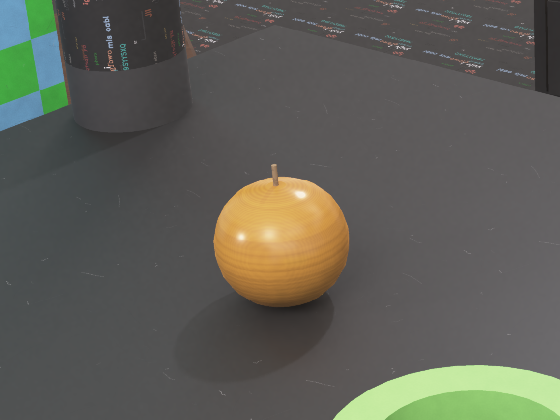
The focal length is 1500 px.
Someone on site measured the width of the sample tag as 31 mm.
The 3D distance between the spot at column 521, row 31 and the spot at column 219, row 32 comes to 705 mm.
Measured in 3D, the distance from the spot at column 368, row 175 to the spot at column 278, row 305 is 161 mm.
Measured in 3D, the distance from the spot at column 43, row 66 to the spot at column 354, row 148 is 528 mm.
